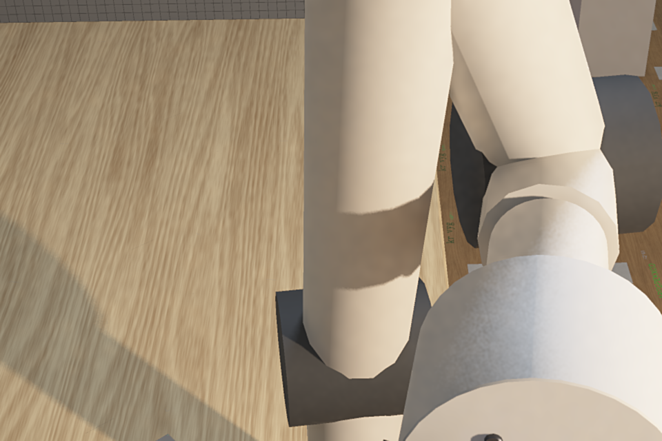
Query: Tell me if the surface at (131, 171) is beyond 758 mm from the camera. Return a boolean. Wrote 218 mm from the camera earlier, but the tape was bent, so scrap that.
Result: True
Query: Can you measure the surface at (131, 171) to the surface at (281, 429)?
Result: 332 mm
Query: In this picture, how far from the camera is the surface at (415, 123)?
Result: 397 mm
